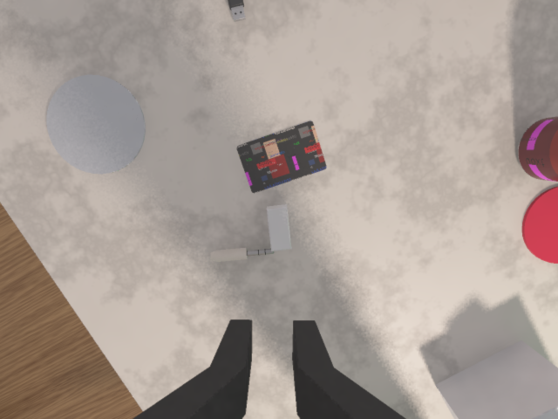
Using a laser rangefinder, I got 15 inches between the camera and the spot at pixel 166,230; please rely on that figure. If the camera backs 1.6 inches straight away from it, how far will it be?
16.6 inches
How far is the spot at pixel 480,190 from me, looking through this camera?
14.9 inches
